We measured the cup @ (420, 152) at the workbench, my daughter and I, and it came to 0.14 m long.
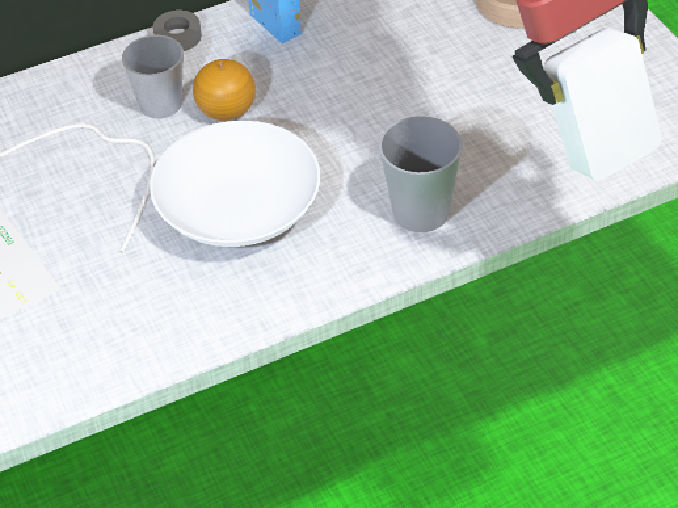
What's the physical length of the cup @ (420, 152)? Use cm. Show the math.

Real size = 14.0 cm (your figure)
No estimate is needed, so the answer is 14.0 cm.
